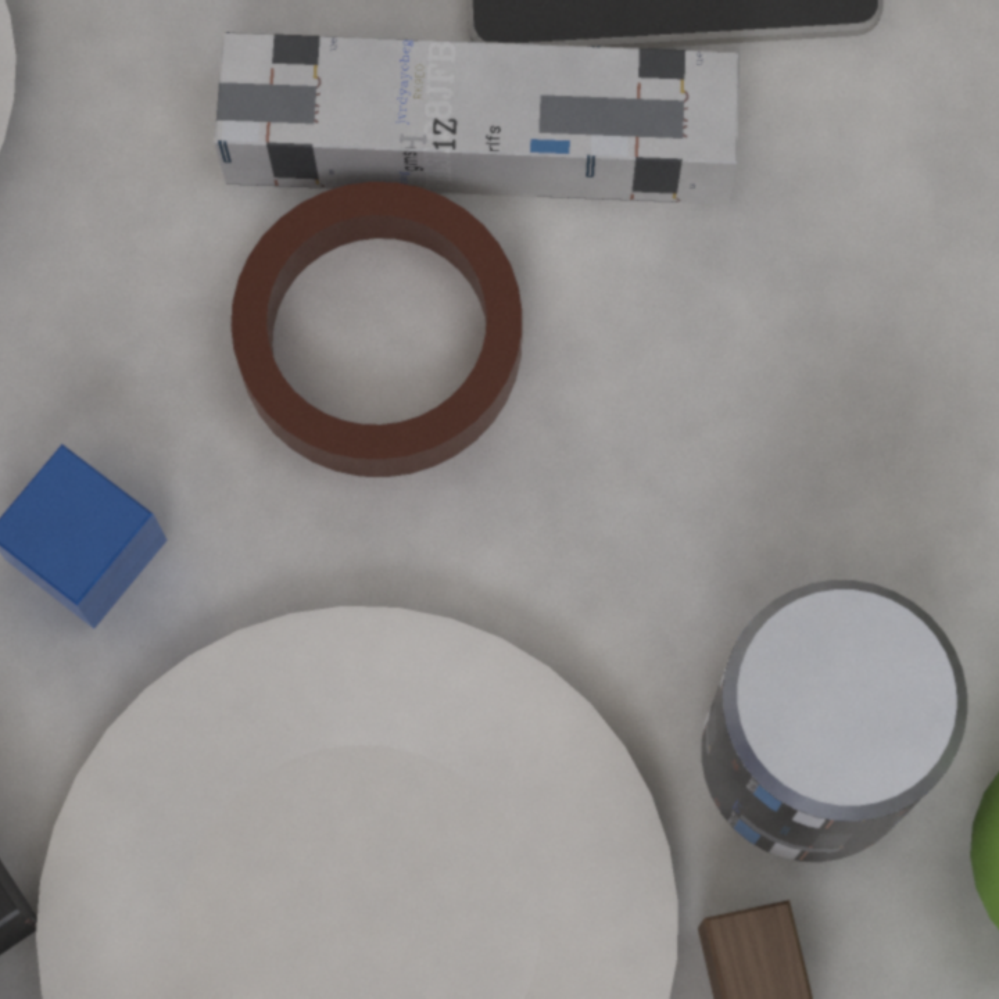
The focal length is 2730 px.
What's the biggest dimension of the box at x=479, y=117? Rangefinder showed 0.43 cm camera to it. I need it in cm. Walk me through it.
0.43 cm can't be right, so I'll go by the picture.
Distance: about 94.3 cm
Opposite edges: (217, 108), (737, 128)
Apparent size = sqrt((737 - 217)^2 + (128 - 108)^2) = 520 px
True size = distance * apparent size / focal length = 94.3 * 520 / 2730 = 18.0 cm
